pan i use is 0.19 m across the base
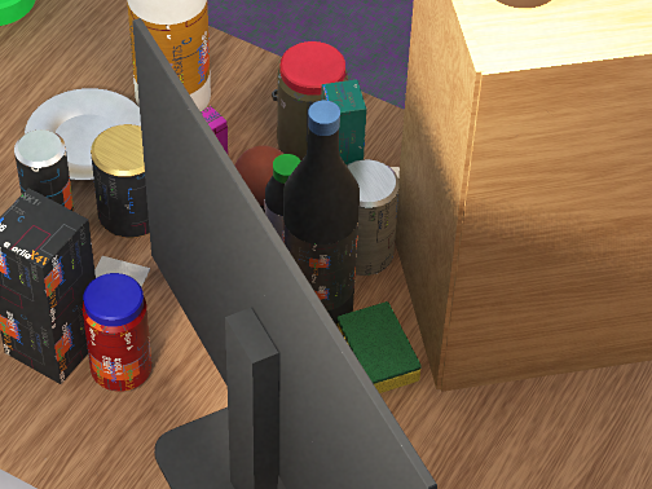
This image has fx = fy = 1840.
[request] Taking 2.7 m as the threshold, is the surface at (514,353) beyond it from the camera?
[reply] no
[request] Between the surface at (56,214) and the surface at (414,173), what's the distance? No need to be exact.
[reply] 0.4 m
